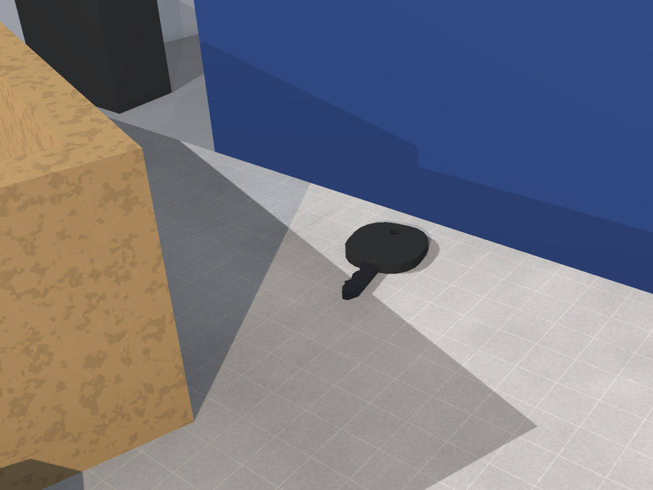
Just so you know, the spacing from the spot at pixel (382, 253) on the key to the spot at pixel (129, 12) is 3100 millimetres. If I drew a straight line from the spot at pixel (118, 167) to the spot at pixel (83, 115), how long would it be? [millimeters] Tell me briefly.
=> 29 millimeters
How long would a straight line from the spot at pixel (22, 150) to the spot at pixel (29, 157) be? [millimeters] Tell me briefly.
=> It comes to 65 millimeters.
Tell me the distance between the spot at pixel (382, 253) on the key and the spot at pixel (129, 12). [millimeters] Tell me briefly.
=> 3100 millimeters
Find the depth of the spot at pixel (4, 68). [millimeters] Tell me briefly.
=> The depth is 235 millimeters.
